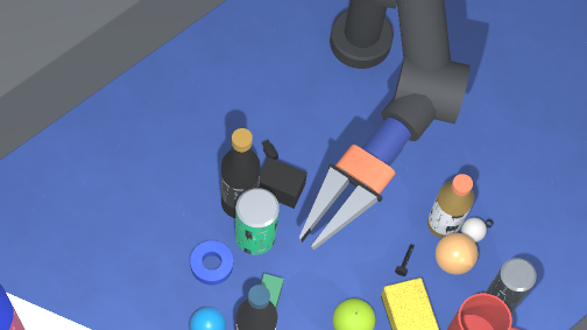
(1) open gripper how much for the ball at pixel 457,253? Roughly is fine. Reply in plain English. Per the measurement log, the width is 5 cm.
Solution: 5 cm
